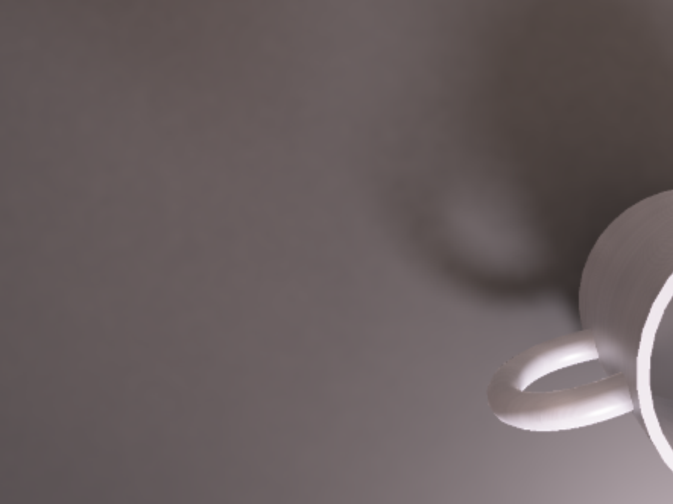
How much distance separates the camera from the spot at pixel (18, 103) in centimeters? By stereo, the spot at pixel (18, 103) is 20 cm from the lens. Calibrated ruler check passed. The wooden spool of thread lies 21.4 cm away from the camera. 20 cm
